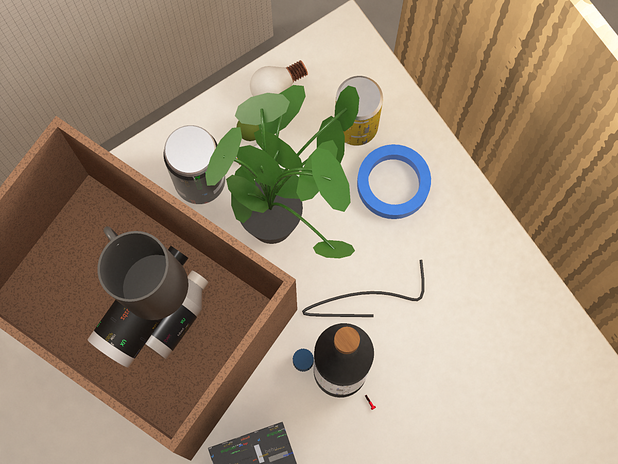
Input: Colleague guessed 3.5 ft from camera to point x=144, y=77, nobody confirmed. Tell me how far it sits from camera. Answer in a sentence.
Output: The distance from the camera to point x=144, y=77 is 7.5 ft.
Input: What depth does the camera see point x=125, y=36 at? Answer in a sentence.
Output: The distance from the camera to point x=125, y=36 is 6.8 ft.
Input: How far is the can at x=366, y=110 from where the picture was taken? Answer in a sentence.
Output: The camera sees the can at x=366, y=110 at a depth of 5.3 ft.
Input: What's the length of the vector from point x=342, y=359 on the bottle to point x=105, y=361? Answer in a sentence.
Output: The direct distance between point x=342, y=359 on the bottle and point x=105, y=361 works out to 1.3 ft.
